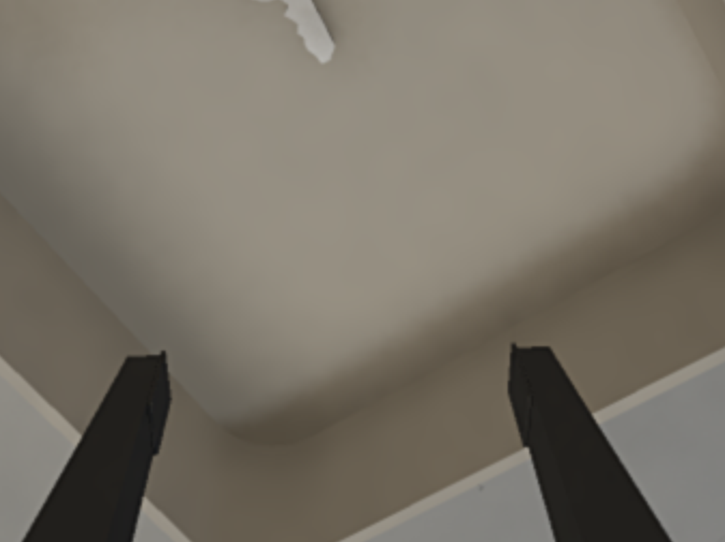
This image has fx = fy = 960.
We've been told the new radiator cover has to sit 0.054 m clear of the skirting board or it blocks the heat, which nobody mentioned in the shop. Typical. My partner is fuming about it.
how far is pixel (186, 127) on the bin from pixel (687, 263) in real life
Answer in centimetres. 15.4 centimetres
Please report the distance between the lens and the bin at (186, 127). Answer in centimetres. 28.1 centimetres
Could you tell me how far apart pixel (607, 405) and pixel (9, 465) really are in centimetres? 21.6 centimetres
